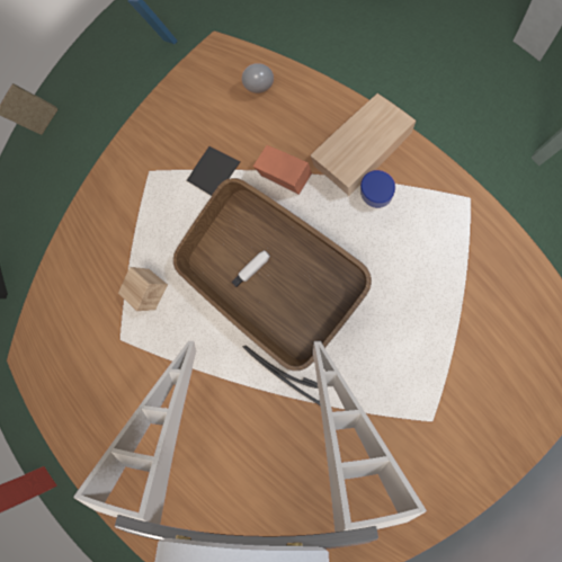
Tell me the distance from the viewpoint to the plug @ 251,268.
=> 304 millimetres.
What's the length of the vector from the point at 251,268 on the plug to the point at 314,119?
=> 198 millimetres.
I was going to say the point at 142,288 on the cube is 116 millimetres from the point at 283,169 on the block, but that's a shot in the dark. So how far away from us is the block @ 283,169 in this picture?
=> 282 millimetres.
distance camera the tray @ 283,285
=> 306 millimetres.
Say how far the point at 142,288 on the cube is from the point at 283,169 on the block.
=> 212 millimetres.
